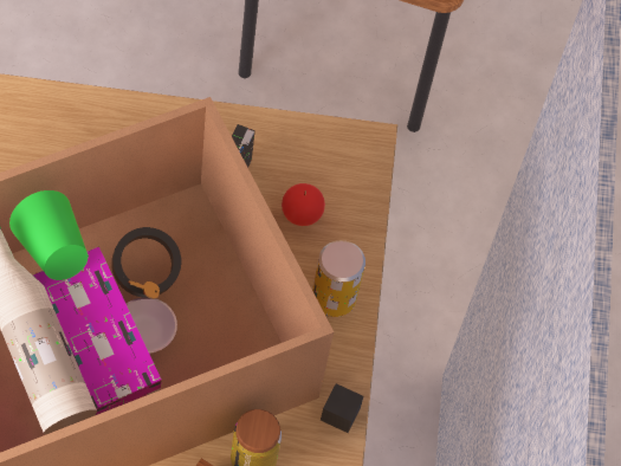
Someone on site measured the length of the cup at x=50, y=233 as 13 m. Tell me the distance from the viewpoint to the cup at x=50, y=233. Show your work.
13 m can't be right, so I'll go by the picture.
Real size ≈ 12.6 cm
Opposite edges: (25, 197), (82, 268)
Apparent size = √((82 - 25)² + (268 - 197)²) = 91 px
Focal length ≈ 1820 px
Depth = focal length × real size / apparent size = 1820 × 12.6 / 91 = 252.0 cm
